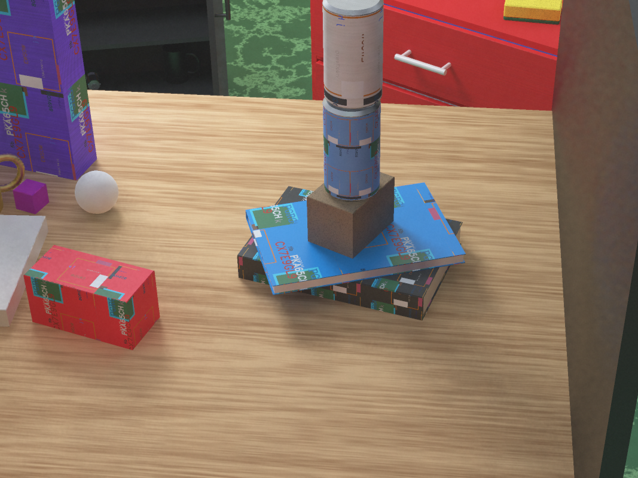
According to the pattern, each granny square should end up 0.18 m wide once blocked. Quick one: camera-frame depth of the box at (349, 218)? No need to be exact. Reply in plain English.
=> Maybe 1.47 m.
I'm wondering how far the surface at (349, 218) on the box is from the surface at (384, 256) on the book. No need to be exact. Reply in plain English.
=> I get 0.07 m.
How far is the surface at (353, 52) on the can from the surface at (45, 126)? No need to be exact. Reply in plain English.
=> ~0.53 m
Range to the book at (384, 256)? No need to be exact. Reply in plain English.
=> Approximately 1.5 m.
